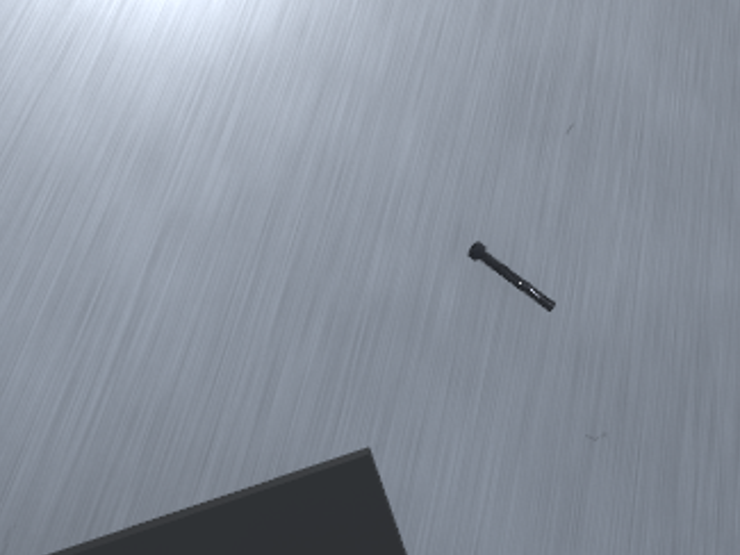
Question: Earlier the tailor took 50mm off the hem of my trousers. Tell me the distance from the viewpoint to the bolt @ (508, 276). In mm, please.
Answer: roughly 262mm

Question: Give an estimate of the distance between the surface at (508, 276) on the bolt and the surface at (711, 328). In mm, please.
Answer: roughly 67mm

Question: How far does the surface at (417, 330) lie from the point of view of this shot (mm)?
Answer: roughly 248mm

